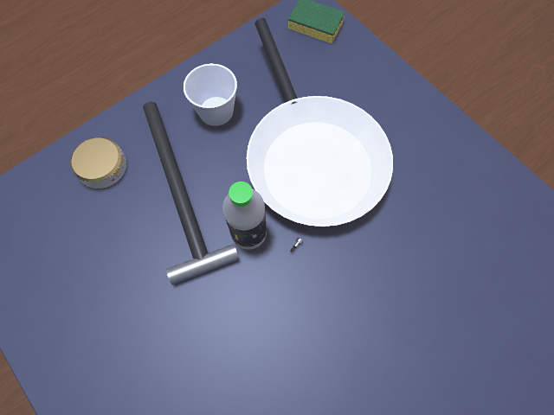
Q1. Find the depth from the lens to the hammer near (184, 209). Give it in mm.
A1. 688

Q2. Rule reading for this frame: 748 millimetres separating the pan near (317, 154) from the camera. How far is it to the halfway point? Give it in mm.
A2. 374

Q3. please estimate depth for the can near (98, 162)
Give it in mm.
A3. 708

